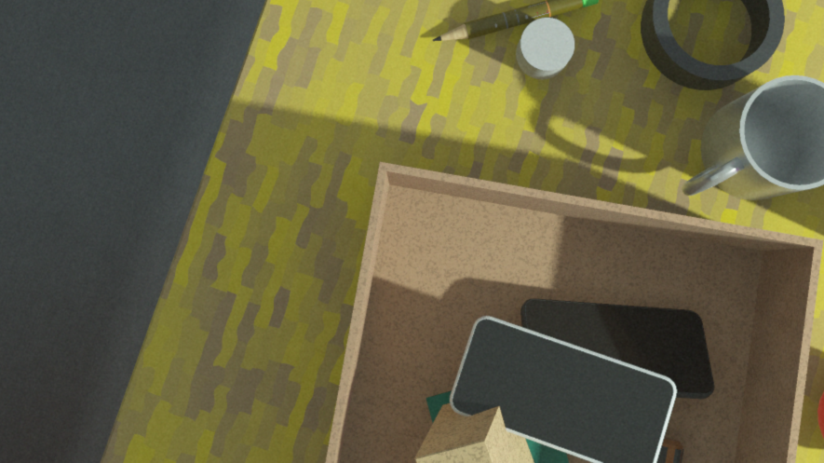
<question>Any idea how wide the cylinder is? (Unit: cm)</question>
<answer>4 cm</answer>
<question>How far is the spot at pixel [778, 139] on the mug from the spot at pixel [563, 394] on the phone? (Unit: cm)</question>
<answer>26.7 cm</answer>
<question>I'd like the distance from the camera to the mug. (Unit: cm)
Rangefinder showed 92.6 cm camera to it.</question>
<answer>92.6 cm</answer>
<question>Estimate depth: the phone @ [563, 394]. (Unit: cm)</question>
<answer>82.8 cm</answer>
